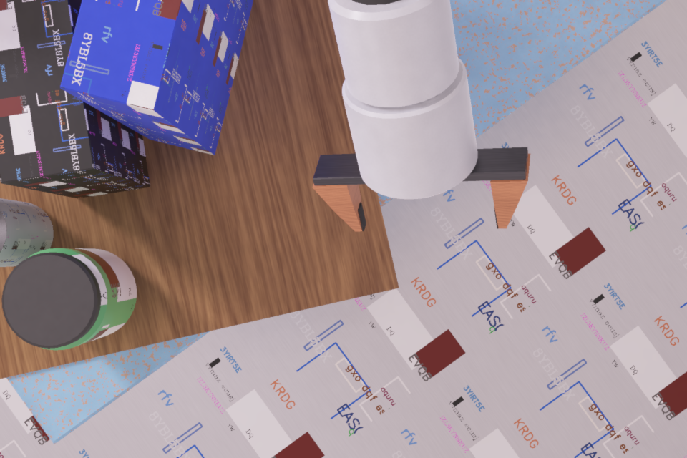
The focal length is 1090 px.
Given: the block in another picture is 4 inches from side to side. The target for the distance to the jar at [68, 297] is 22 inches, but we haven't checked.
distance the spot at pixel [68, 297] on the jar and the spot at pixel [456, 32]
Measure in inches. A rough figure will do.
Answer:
roughly 15 inches
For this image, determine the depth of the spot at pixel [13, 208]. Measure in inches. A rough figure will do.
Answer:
roughly 32 inches
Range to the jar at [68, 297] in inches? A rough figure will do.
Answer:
roughly 30 inches
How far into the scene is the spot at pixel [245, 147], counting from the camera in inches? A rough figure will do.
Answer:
roughly 36 inches
